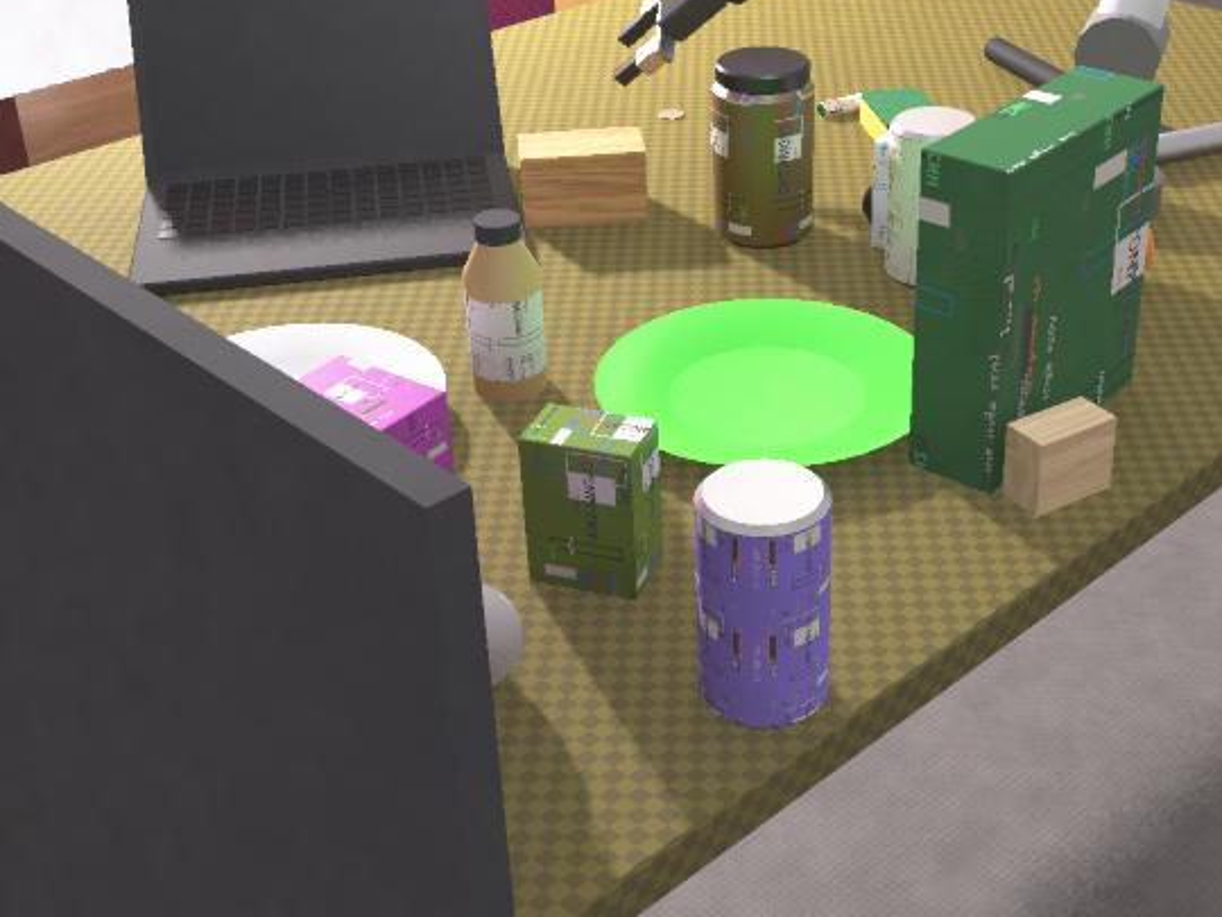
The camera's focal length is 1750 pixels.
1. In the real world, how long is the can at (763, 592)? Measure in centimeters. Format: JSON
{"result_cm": 13.2}
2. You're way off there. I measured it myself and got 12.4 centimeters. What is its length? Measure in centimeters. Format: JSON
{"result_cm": 12.4}
